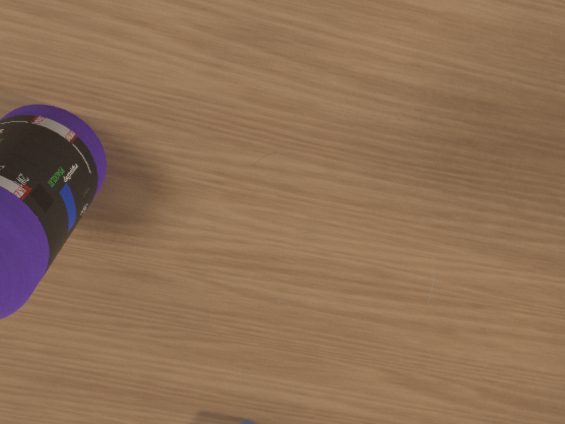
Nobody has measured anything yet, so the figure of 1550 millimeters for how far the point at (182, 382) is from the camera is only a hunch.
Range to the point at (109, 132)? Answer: 314 millimeters
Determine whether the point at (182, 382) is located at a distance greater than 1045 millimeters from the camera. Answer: no
